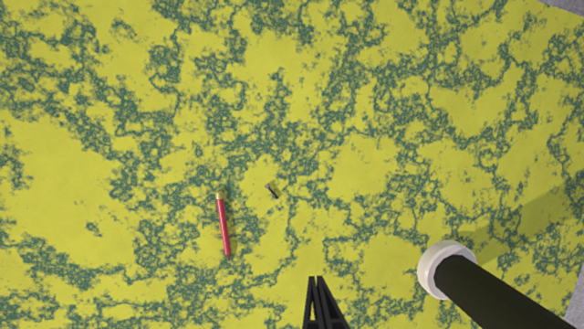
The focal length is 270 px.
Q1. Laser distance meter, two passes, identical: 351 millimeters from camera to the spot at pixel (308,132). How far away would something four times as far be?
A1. It works out to 1404 millimeters.

